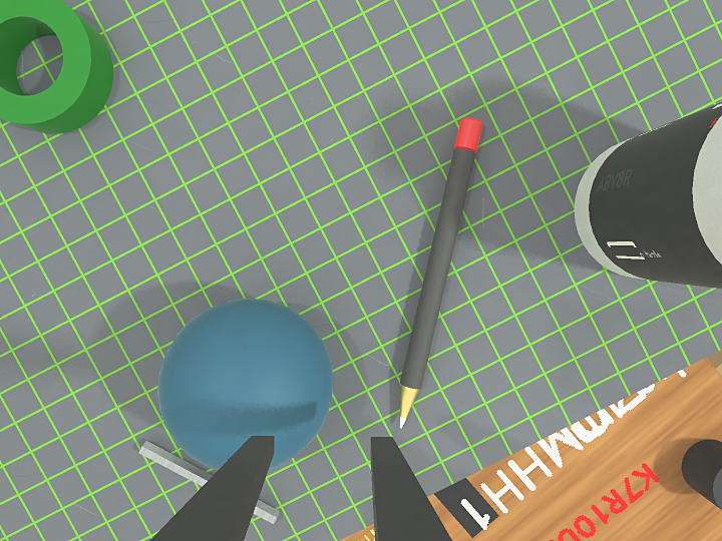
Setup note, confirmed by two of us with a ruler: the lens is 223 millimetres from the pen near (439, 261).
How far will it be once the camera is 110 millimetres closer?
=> Going by the figure you gave, it's 113 millimetres.
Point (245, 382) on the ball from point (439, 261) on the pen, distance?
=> It comes to 99 millimetres.
